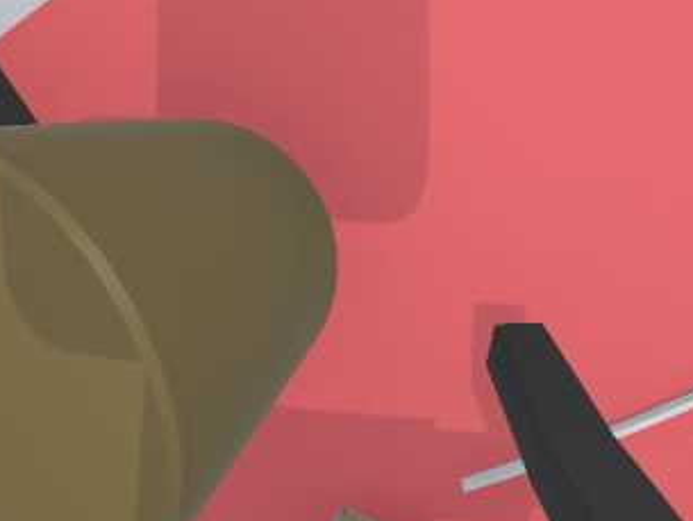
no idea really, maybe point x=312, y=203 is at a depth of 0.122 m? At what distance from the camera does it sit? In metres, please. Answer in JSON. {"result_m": 0.117}
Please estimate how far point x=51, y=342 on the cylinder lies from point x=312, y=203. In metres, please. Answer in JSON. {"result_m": 0.069}
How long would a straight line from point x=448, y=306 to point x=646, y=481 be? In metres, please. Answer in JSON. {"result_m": 0.055}
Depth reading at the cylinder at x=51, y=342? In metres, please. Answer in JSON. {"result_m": 0.052}
